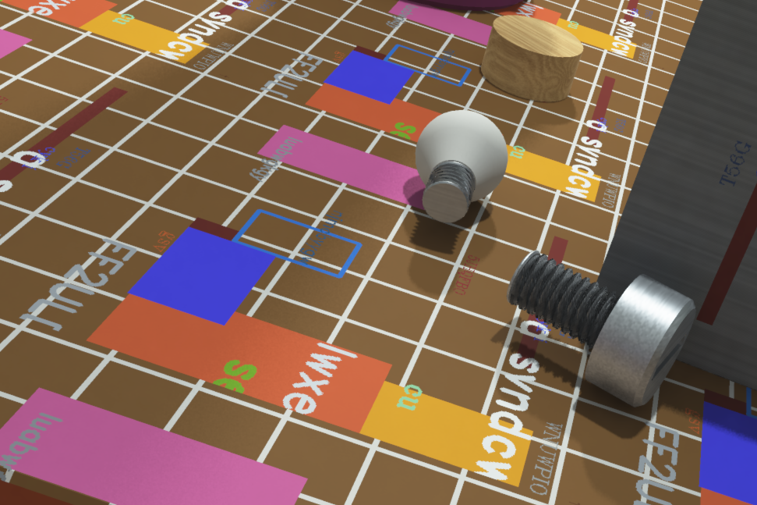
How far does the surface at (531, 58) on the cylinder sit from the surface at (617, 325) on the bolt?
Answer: About 21.8 centimetres.
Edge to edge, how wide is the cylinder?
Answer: About 4.3 centimetres.
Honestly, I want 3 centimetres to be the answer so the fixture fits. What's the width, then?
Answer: About 4.3 centimetres.
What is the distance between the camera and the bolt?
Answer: About 33.3 centimetres.
